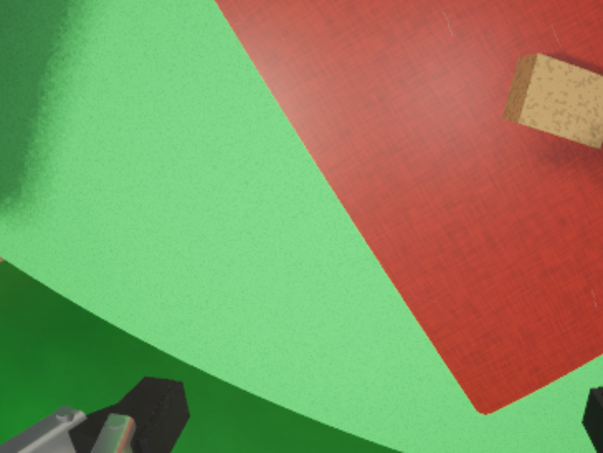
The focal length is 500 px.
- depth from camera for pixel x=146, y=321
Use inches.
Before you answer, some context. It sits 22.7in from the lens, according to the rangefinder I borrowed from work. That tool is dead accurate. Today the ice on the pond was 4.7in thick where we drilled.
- 22.7in.
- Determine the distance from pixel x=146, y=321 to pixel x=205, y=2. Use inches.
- 14.3in.
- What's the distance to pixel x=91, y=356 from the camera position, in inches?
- 28.2in.
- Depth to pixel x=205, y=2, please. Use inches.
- 18.2in.
